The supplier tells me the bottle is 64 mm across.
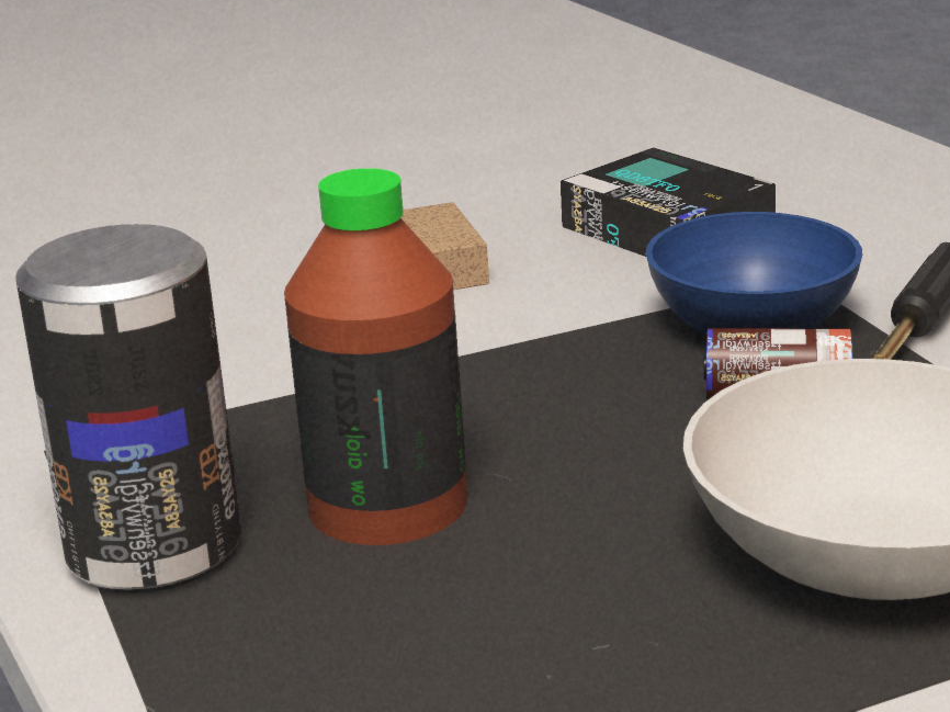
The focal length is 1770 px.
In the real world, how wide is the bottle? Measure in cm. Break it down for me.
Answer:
Actual span ≈ 6.4 cm (your figure)
There's nothing to calculate: the width is 6.4 cm.
